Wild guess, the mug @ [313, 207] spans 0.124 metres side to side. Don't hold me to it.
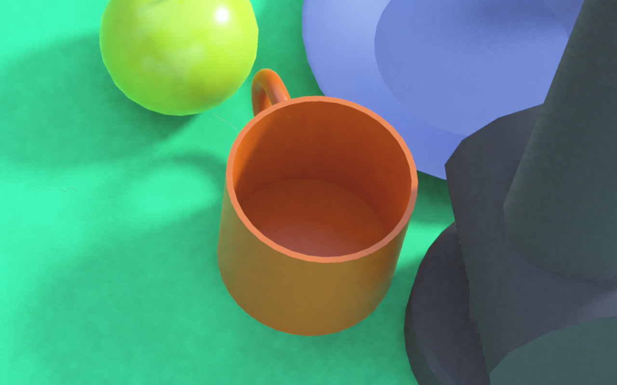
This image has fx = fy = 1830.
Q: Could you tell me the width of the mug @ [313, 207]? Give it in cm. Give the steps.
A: Depth ~ 86.6 cm
Opposite edges: (224, 184), (404, 239)
Apparent size = sqrt((404 - 224)**2 + (239 - 184)**2) = 188 px
Physical size = depth * apparent size / focal length = 86.6 * 188 / 1830 = 8.9 cm
